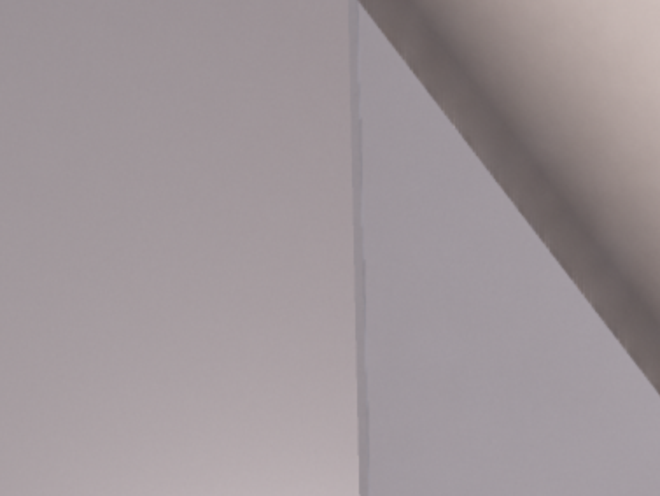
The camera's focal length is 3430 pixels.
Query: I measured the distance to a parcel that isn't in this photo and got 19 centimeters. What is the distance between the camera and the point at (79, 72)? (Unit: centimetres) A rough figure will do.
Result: 82 centimeters.
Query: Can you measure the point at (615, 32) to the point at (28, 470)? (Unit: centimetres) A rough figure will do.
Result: 61 centimeters.
